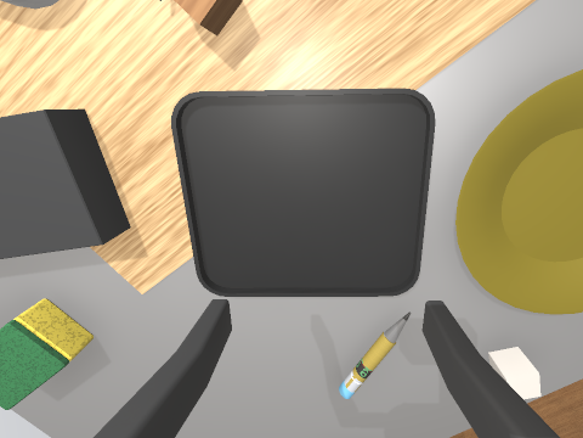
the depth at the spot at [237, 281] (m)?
around 0.259 m
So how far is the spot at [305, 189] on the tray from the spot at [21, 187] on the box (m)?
around 0.196 m
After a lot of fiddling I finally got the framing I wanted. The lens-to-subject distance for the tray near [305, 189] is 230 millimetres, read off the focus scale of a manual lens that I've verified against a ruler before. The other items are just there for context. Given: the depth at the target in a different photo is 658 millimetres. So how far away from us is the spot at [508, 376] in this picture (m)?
around 0.252 m
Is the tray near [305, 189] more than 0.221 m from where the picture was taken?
yes
